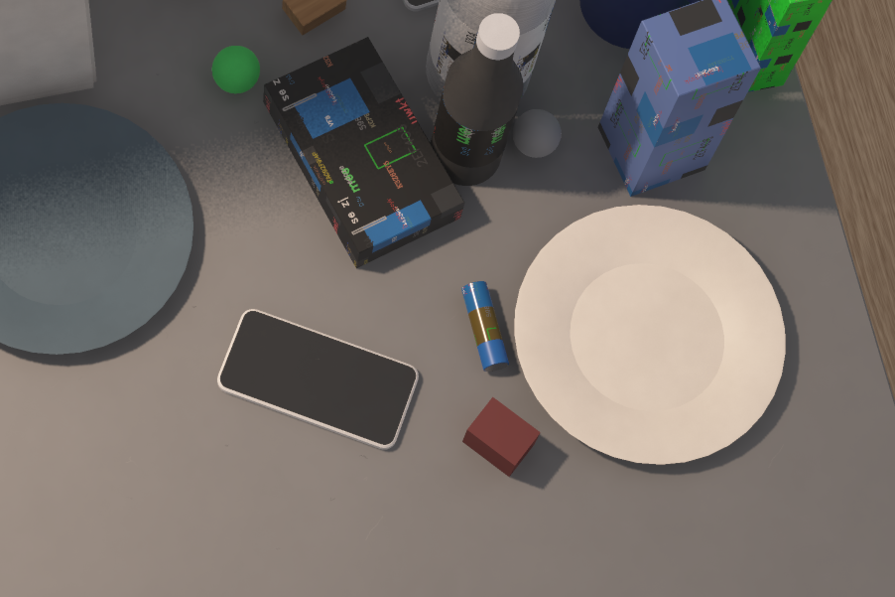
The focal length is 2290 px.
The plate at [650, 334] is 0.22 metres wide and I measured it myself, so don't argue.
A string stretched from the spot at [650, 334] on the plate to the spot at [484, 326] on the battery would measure 0.14 metres.
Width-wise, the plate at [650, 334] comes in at 0.22 metres.
